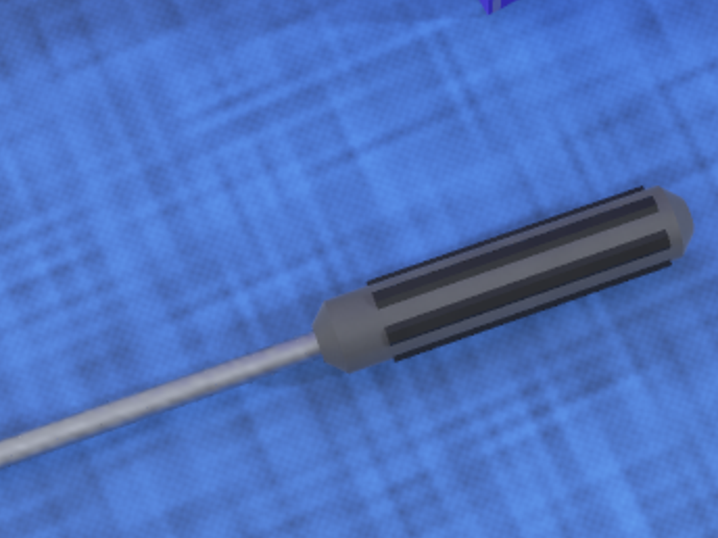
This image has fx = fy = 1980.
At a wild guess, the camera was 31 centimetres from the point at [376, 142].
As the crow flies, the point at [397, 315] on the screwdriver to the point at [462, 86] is 4.3 centimetres.
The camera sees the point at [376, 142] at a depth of 31.4 centimetres.
